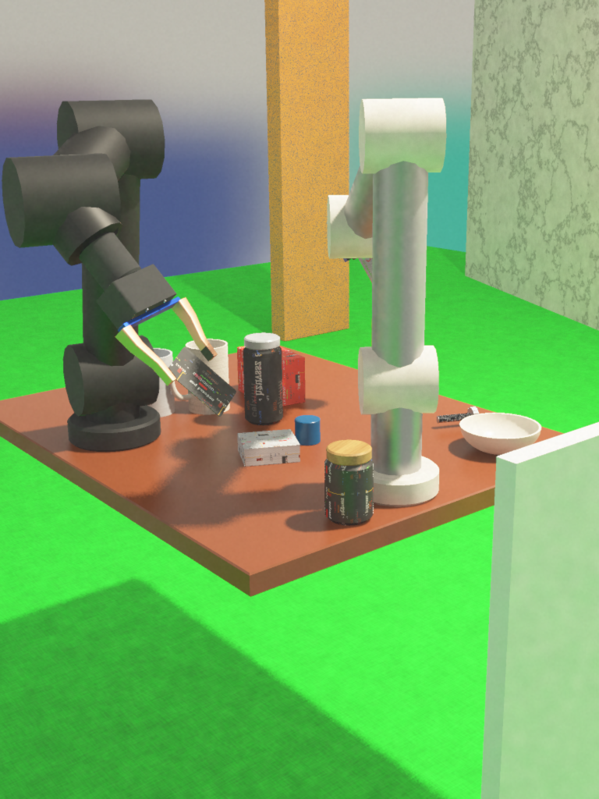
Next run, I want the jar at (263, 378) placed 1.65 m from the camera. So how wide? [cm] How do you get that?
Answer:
Depth ~ 161.0 cm
Edge pixels: (243, 379), (281, 378)
Size in pixels = sqrt((281 - 243)**2 + (379 - 378)**2) = 38 px
Focal length ~ 1020 px
Real size = depth * size in pixels / focal length = 161.0 * 38 / 1020 = 6.0 cm
